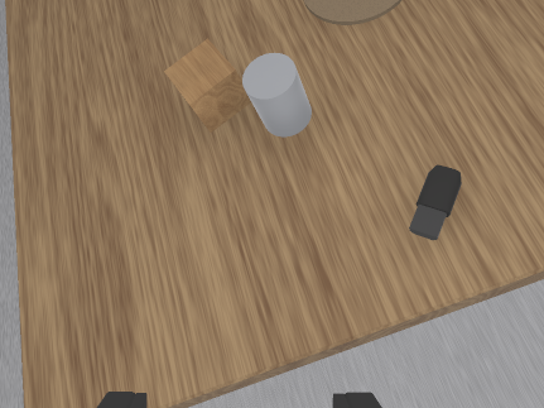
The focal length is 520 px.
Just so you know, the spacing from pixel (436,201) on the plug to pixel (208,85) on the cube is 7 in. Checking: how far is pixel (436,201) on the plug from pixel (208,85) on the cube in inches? 7
